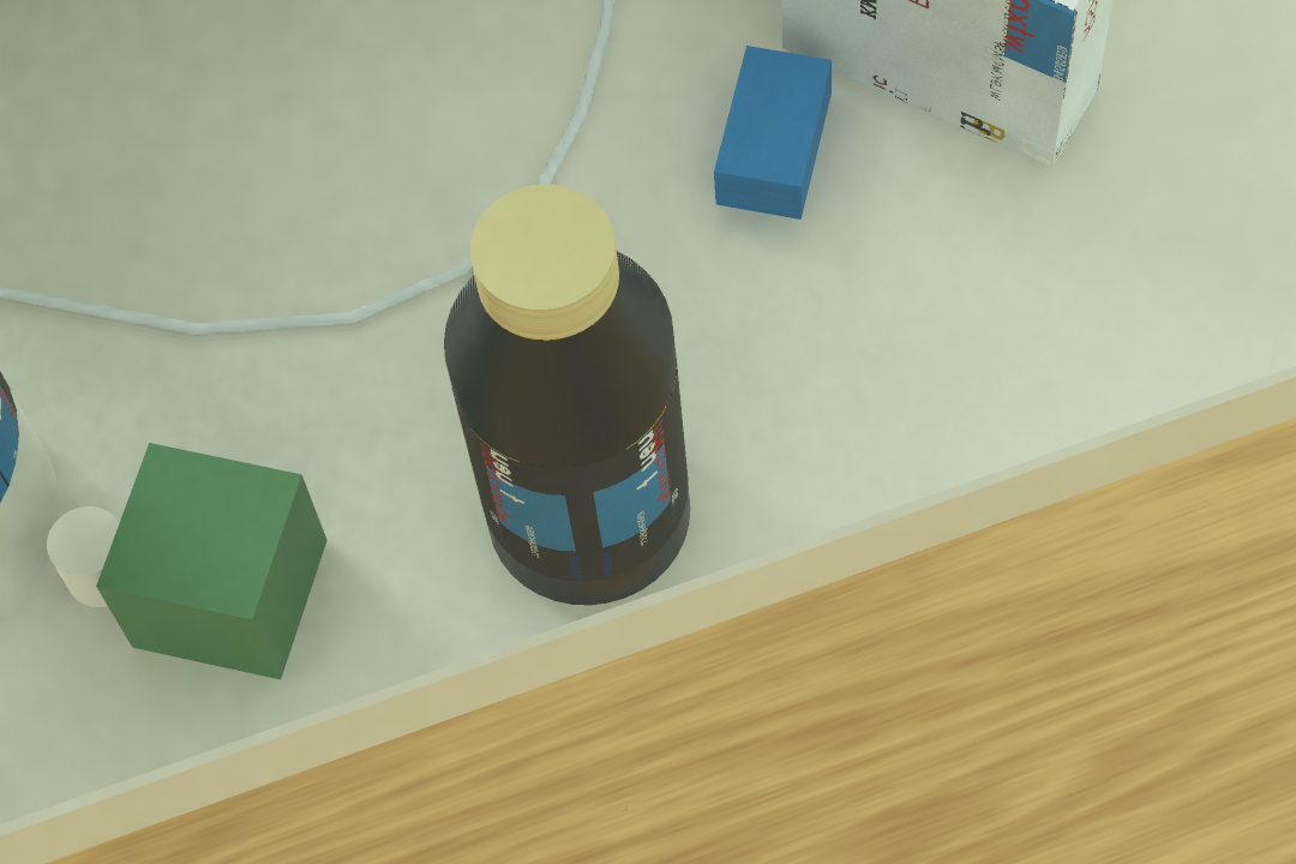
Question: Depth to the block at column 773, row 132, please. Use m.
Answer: 0.72 meters

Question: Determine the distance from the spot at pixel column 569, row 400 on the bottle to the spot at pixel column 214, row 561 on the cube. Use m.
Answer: 0.11 meters

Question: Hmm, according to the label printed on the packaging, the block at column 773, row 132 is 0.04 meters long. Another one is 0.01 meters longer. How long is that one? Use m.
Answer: 0.05 meters

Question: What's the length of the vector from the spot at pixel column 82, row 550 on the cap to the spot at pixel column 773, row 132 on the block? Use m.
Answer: 0.19 meters

